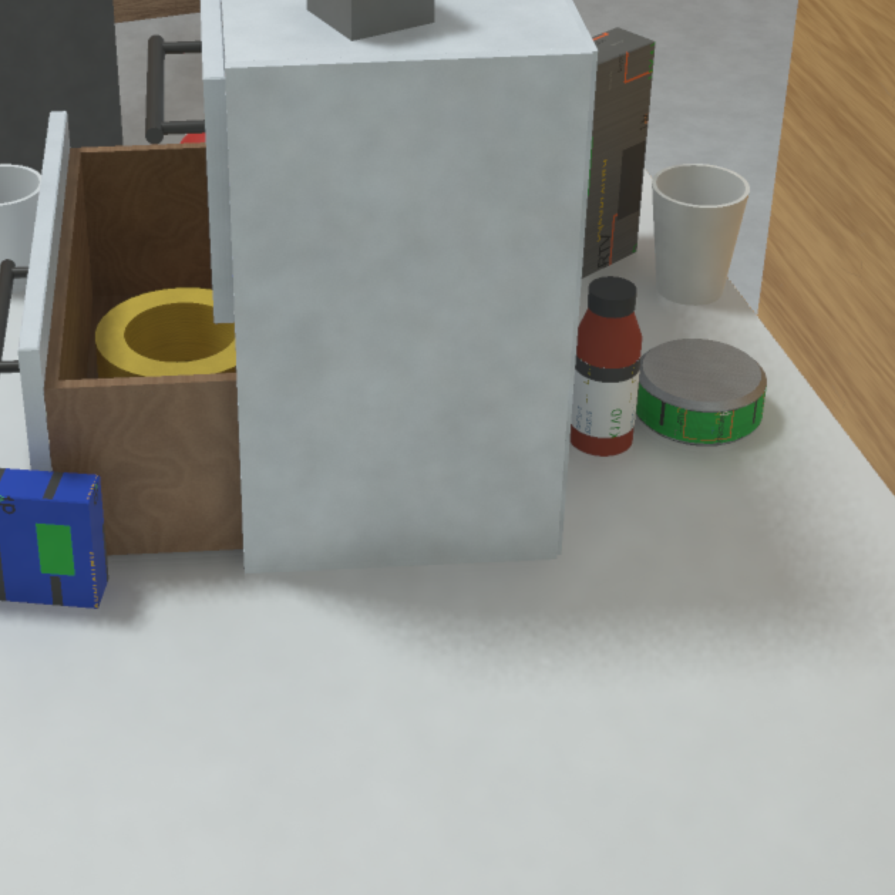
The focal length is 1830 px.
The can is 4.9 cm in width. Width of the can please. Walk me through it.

Actual span ~ 4.9 cm (as stated)
There's nothing to calculate: the width is 4.9 cm.
